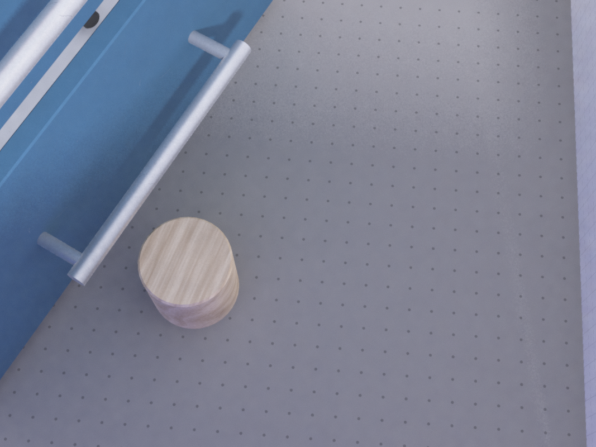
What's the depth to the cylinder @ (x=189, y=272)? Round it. About 0.51 m from the camera.
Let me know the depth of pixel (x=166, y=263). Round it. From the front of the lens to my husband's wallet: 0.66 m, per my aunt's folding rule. Approximately 0.51 m.
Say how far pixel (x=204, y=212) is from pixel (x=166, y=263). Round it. 0.08 m
